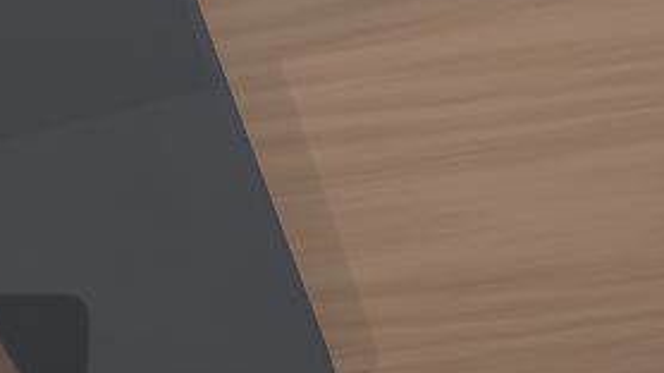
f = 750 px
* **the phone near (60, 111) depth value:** 14.7 centimeters
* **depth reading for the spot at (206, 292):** 17.2 centimeters
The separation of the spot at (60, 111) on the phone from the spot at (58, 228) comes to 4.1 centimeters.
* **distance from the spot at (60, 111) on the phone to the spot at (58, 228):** 4.1 centimeters
